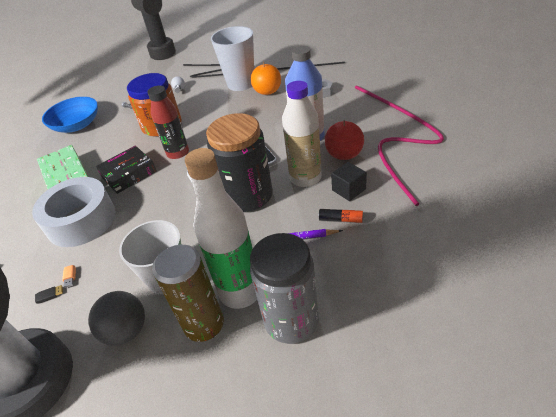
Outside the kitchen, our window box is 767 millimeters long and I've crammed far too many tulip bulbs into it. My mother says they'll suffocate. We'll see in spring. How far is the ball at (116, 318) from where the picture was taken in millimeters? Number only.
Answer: 516
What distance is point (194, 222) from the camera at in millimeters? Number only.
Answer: 491
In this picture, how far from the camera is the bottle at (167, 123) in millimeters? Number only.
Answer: 769
